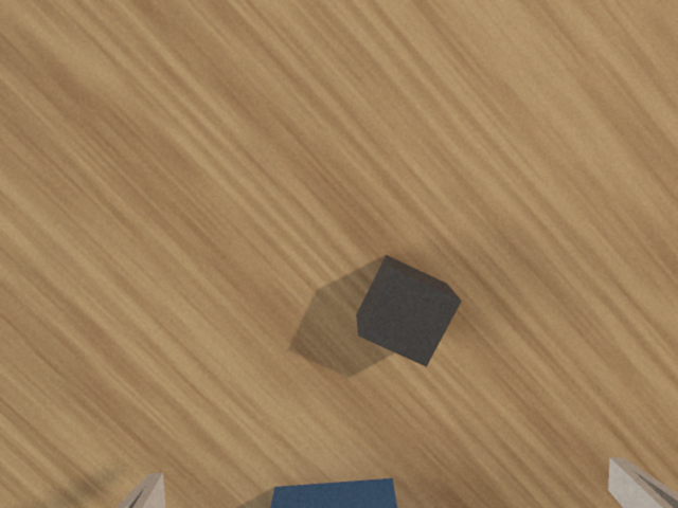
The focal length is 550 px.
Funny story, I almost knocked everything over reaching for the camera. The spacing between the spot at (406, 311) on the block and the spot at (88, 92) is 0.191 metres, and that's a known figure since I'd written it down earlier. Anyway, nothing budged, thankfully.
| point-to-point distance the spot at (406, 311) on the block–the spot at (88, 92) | 0.191 metres. |
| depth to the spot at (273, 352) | 0.3 metres. |
